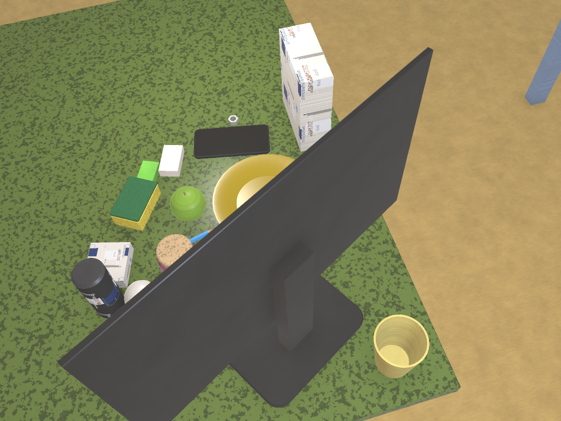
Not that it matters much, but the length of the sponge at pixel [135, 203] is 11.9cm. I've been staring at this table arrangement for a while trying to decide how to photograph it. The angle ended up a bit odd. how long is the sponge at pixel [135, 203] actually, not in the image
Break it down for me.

Real size = 11.9 cm (your figure)
There's nothing to calculate: the length is 11.9 cm.
